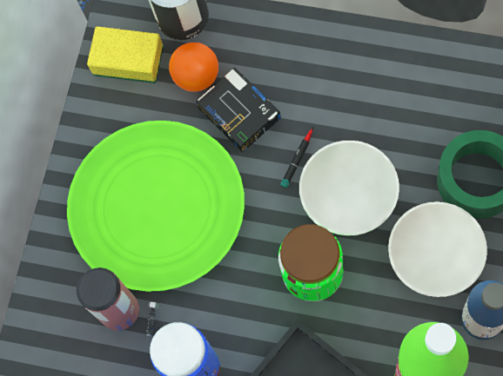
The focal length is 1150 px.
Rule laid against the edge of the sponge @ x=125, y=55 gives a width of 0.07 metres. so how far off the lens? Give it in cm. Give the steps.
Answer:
Real size: about 7.0 cm, as given
Opposite edges: (122, 78), (128, 31)
Size in the image = sqrt((128 - 122)^2 + (78 - 31)^2) = 47 px
Depth = focal length * real size / size in the image = 1150 * 7.0 / 47 = 171.3 cm
